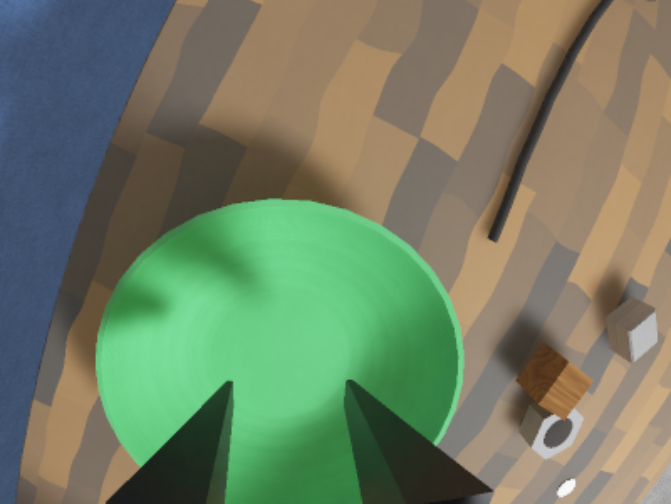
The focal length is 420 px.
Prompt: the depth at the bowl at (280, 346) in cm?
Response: 22.6

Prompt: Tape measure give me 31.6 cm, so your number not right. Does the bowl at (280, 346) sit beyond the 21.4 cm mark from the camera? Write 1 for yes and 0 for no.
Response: 1

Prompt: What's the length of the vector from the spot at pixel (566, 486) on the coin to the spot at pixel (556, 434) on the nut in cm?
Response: 11.1

